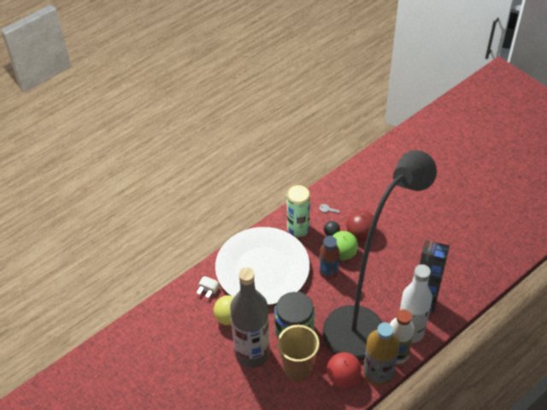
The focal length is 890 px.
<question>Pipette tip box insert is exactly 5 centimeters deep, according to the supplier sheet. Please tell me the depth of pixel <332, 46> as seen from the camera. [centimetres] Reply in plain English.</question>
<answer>Depth: 361 centimeters.</answer>
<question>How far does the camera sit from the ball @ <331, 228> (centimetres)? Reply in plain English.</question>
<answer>It's 206 centimeters away.</answer>
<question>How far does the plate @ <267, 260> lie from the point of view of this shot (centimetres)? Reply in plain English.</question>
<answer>Somewhere near 205 centimeters.</answer>
